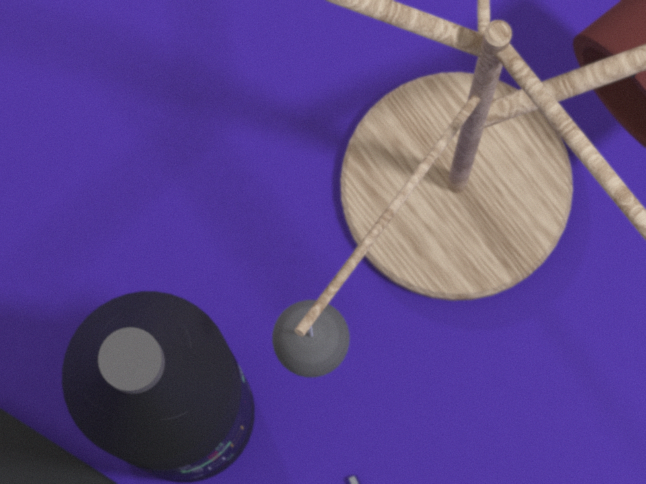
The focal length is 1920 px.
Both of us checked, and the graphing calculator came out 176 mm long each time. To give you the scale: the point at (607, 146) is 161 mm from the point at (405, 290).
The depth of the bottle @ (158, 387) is 932 mm.
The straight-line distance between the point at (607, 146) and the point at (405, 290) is 161 mm.
